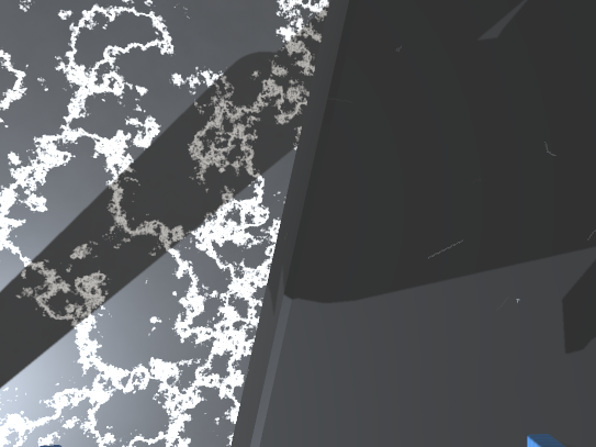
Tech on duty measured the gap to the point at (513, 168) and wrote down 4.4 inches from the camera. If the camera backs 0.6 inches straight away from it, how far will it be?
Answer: 5 inches
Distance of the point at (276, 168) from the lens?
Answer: around 23.8 inches
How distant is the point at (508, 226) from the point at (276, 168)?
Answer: around 19.8 inches
